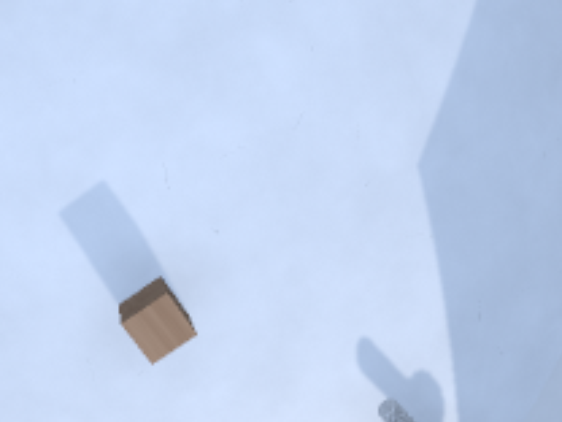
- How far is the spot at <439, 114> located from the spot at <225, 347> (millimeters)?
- They're about 210 millimeters apart.
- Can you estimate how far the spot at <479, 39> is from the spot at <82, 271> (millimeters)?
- 307 millimeters or so.
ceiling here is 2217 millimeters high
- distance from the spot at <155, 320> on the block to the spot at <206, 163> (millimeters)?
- My estimate is 98 millimeters.
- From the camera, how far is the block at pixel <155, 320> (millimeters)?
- I'd estimate 349 millimeters.
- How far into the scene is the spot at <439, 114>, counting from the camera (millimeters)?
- Around 413 millimeters.
